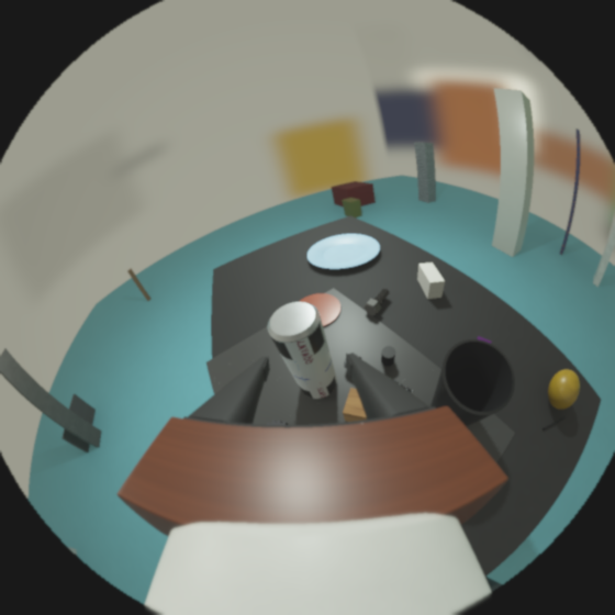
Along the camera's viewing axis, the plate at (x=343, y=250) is 550 millimetres out.
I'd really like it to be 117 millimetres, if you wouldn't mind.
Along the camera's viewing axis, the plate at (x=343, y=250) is 550 millimetres out.
